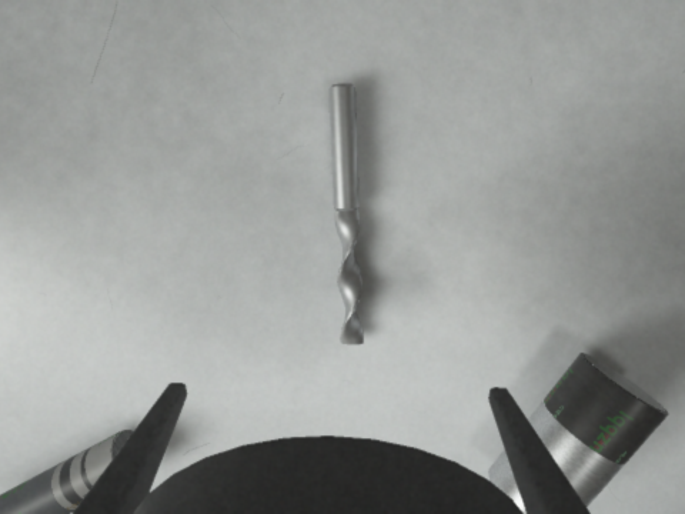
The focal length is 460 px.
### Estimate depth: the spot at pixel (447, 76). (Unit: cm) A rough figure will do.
16 cm

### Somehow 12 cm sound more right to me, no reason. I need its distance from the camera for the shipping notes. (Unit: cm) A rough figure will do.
16 cm

